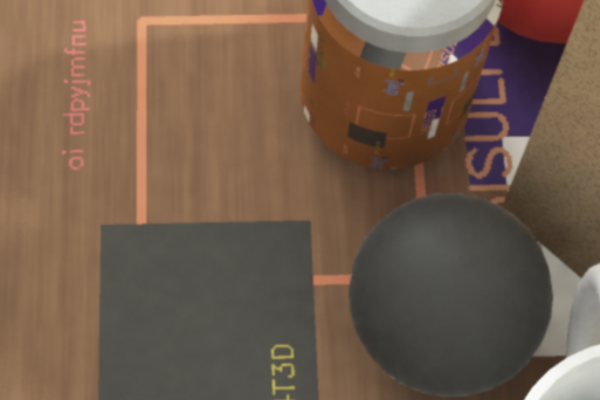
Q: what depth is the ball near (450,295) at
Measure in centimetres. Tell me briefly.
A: Roughly 50.7 centimetres from the viewpoint.
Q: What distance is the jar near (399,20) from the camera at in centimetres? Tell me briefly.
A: 50.2 centimetres.
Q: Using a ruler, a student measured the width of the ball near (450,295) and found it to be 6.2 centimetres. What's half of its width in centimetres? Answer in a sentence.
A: That comes to 3.1 centimetres.
